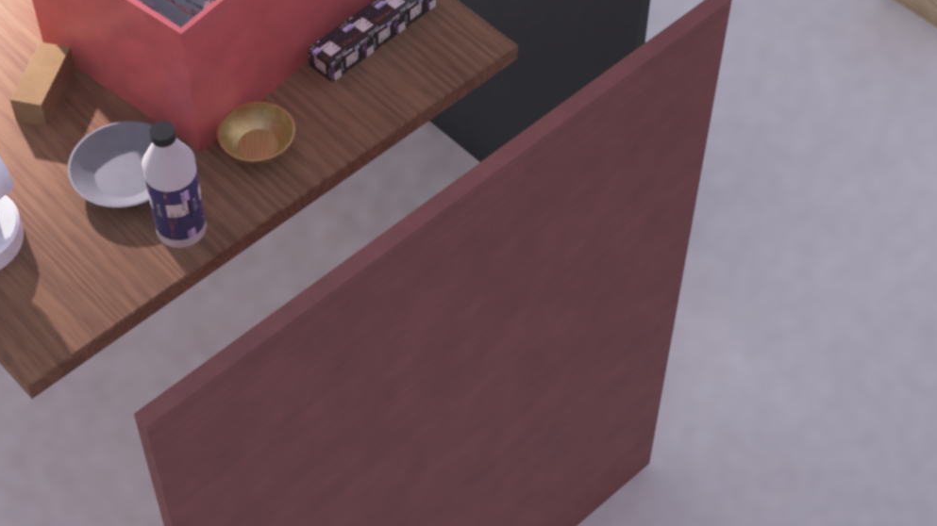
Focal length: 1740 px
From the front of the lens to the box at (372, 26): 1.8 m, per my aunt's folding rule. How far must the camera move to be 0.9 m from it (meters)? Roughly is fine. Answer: It works out to 0.9 m.
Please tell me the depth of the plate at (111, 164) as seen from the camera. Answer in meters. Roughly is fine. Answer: The plate at (111, 164) has a depth from the camera of 1.7 m.
